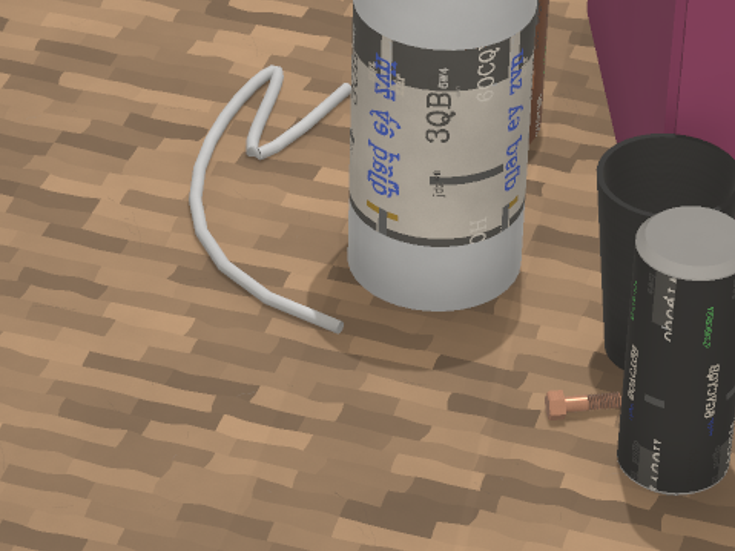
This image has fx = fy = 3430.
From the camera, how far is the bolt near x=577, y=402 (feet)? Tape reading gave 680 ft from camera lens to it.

About 5 ft, going by the photo. Is 680 ft a typo?

